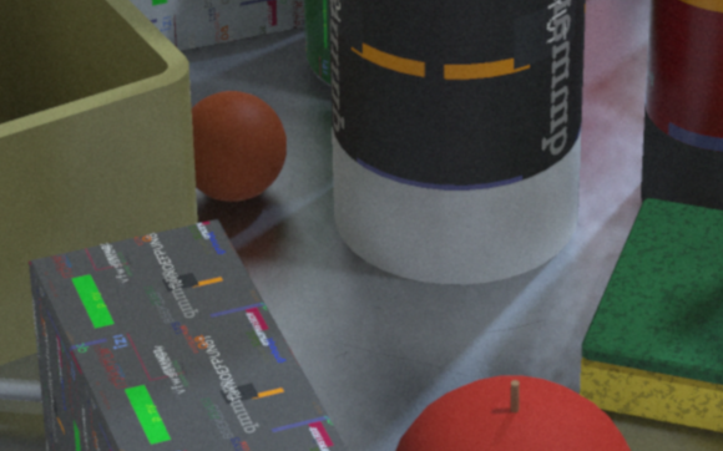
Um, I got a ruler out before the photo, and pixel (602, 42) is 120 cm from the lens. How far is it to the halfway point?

60 cm

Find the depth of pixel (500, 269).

106.9 cm

